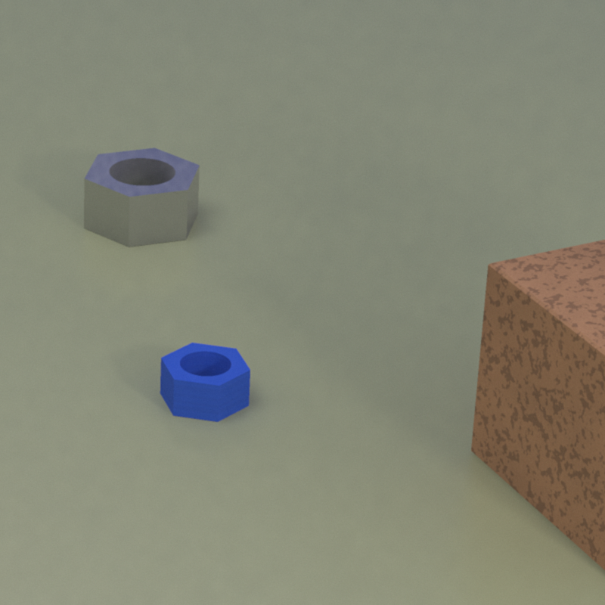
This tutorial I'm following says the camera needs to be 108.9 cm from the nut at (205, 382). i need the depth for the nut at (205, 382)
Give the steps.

True size ~ 2.9 cm
Edges: (160, 379), (249, 385)
Size in pixels = sqrt((249 - 160)**2 + (385 - 379)**2) = 89 px
Focal length ~ 2560 px
Distance = focal length * true size / size in pixels = 2560 * 2.9 / 89 = 83.4 cm
